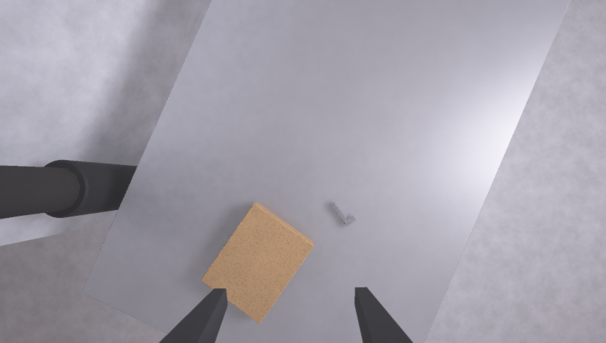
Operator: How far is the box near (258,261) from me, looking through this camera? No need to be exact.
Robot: approximately 39 cm
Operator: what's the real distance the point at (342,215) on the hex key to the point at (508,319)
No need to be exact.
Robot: approximately 131 cm
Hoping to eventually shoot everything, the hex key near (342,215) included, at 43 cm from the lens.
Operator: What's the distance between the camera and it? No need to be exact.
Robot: approximately 40 cm
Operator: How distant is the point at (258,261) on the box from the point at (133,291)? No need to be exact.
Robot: approximately 21 cm
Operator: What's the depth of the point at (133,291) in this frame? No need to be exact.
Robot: approximately 42 cm
